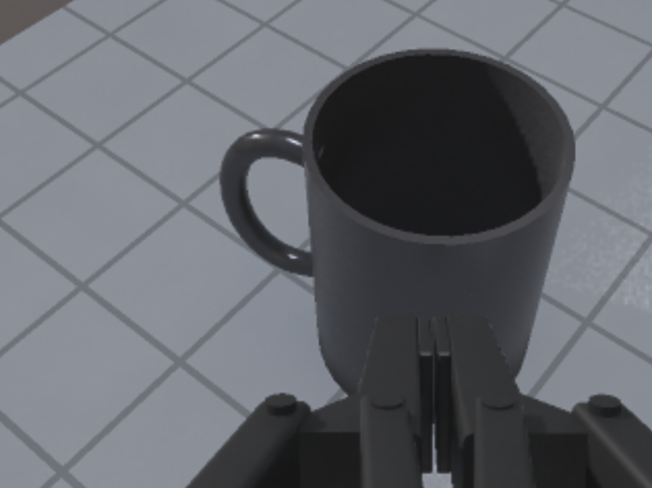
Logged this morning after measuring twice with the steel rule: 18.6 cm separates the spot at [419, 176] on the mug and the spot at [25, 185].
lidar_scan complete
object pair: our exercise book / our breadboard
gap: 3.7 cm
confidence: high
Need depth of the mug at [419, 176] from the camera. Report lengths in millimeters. around 351 mm
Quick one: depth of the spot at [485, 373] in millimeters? around 146 mm
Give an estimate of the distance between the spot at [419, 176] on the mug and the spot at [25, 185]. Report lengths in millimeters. 186 mm
